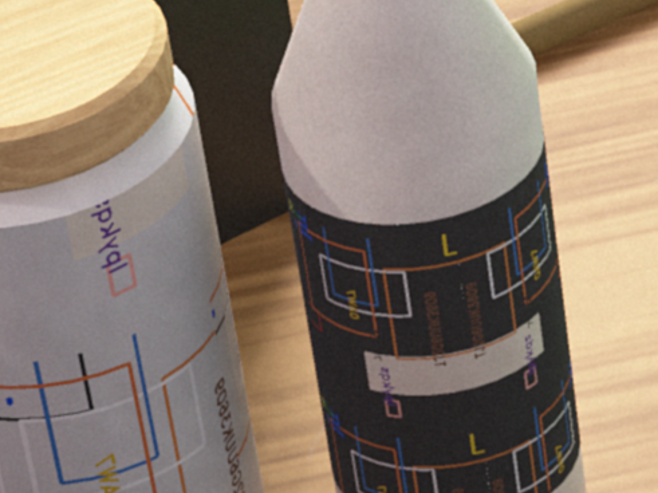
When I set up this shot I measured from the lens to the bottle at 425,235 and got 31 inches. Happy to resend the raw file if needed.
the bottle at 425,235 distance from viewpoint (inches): 31
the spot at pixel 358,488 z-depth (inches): 33
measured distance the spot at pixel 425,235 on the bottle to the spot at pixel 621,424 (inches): 4
